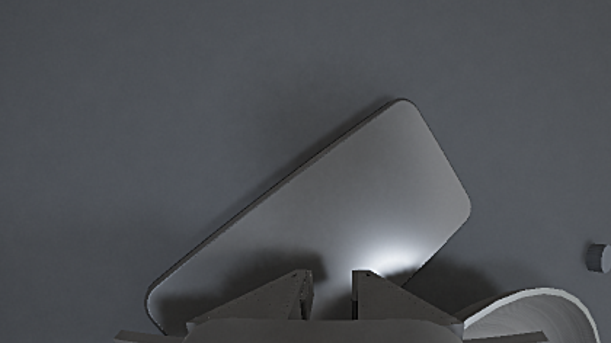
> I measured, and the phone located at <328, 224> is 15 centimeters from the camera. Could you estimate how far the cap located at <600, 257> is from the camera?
Approximately 20.6 centimeters.
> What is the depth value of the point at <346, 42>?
Approximately 16.8 centimeters.
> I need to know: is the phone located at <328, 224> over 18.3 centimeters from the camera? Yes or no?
No.
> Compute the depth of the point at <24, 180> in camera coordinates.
Approximately 12.1 centimeters.
